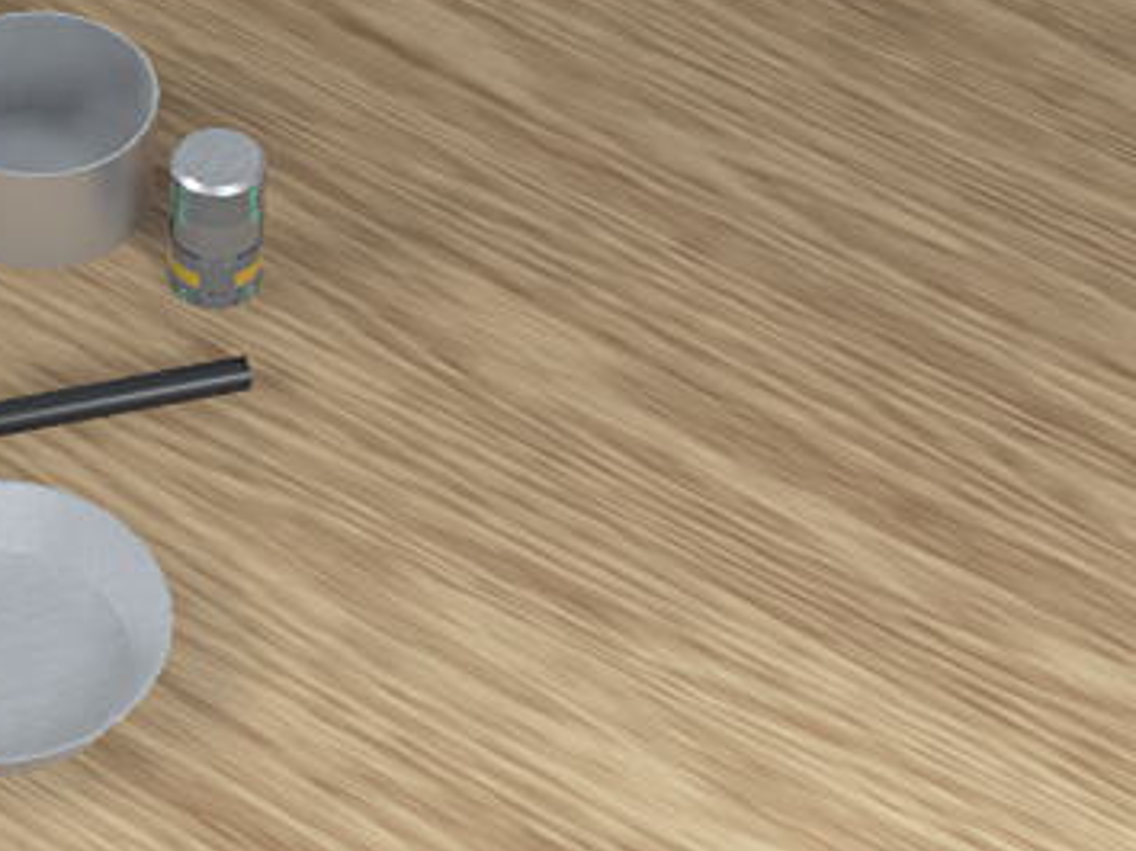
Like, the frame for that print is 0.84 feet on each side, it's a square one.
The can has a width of 0.2 feet.
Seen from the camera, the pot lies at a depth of 10.7 feet.
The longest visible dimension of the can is 0.4 feet.
